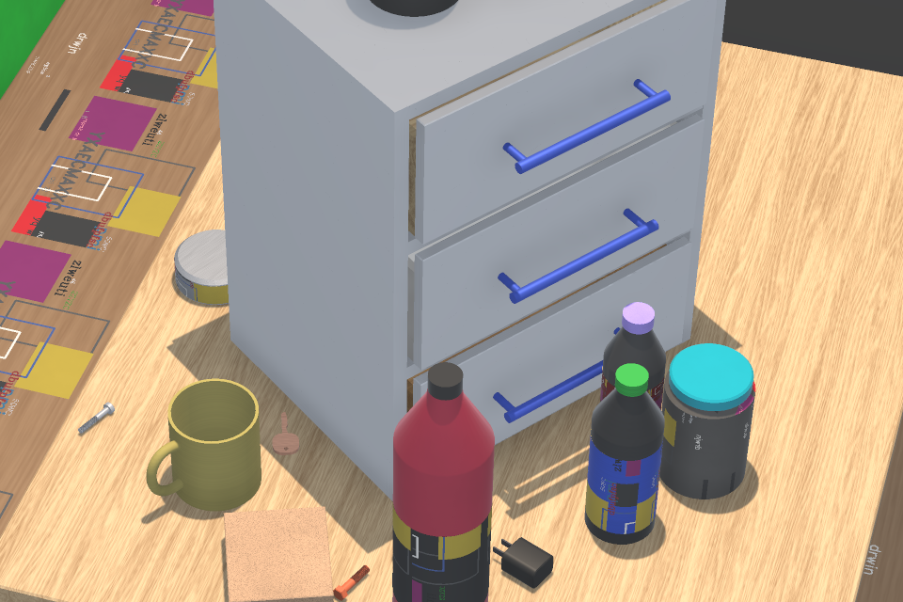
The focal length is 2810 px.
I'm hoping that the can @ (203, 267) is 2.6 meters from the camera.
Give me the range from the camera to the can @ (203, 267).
2.88 meters
